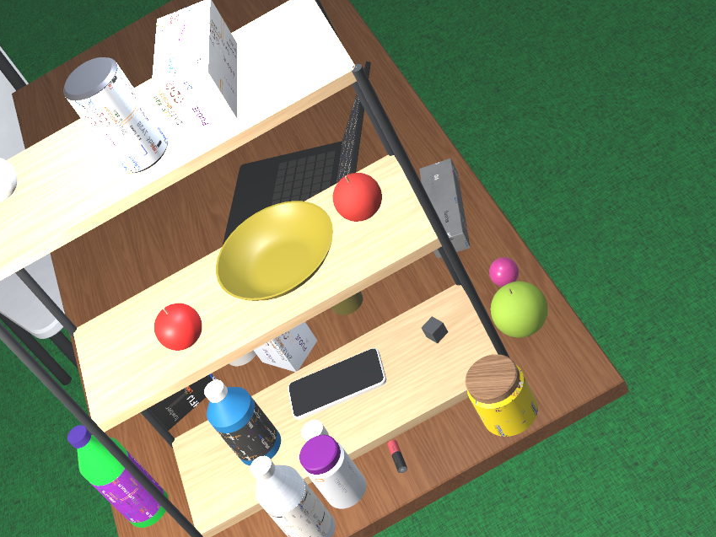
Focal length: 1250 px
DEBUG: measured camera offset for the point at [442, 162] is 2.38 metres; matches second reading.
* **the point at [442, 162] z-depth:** 2.38 metres.
